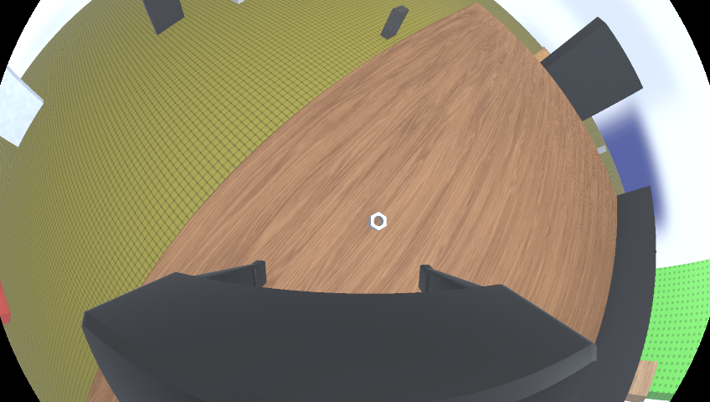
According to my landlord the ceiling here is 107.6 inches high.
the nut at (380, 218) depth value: 11 inches.
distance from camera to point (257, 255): 9.4 inches.
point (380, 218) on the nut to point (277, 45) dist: 51 inches.
